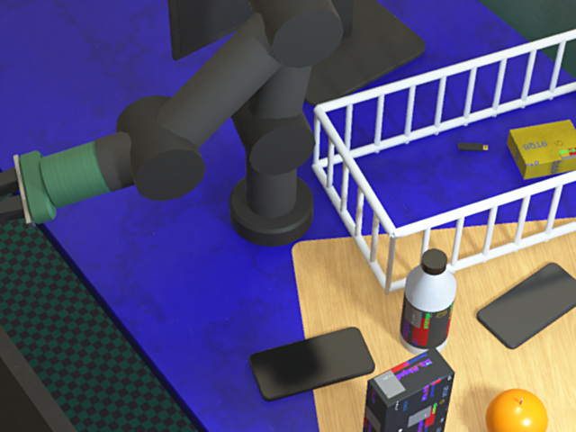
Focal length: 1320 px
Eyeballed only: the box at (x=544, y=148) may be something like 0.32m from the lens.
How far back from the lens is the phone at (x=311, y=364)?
1.61m
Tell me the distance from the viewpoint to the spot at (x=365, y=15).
2.02m
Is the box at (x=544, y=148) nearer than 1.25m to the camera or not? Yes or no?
no
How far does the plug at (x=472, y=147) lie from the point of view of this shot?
1.85m
